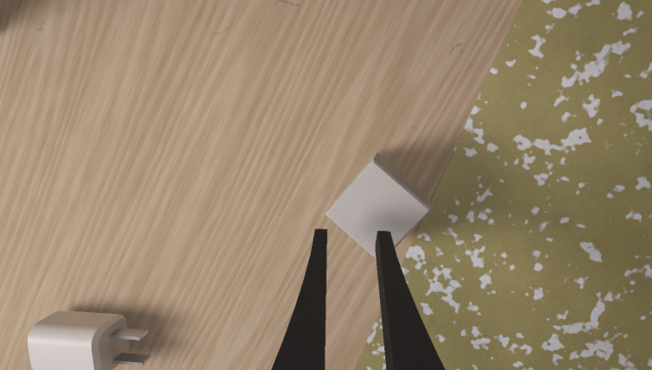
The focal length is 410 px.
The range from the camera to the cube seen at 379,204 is 144mm.
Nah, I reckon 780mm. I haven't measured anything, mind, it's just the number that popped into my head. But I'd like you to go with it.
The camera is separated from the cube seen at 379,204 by 144mm.
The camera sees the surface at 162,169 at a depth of 186mm.
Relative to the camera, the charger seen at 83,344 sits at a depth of 182mm.
